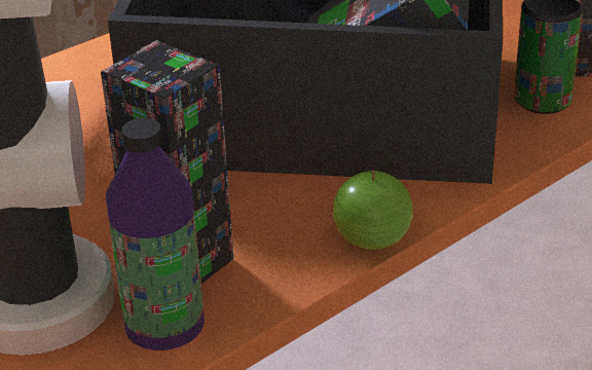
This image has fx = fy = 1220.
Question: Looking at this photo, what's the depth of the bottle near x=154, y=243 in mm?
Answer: about 994 millimetres

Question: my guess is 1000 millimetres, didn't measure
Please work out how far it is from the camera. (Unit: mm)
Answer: about 994 millimetres

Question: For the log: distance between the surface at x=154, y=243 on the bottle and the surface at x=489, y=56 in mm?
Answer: about 381 millimetres

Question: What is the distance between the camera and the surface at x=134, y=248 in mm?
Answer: about 999 millimetres

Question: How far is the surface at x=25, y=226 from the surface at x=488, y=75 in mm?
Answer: about 456 millimetres

